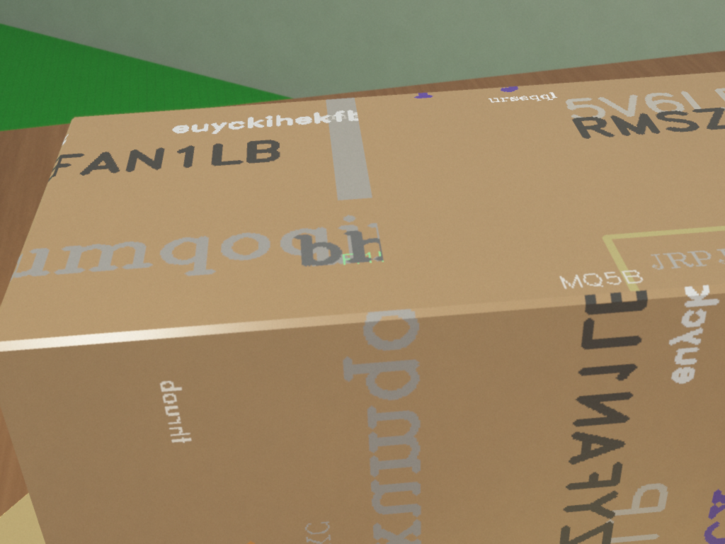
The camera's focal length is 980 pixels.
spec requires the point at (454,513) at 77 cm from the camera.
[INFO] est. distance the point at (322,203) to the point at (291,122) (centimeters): 2.7
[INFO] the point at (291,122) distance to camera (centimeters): 16
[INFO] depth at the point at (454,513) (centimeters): 13.6
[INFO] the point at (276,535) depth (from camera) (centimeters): 13.5
